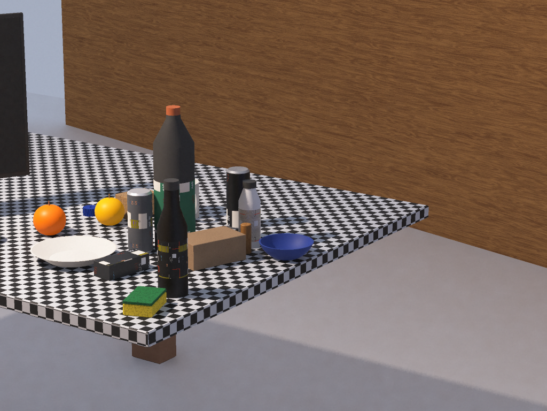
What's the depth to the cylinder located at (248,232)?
About 10.9 feet.
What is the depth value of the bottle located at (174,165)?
About 10.8 feet.
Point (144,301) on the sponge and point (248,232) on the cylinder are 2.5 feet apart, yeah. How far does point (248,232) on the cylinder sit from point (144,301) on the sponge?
2.5 feet.
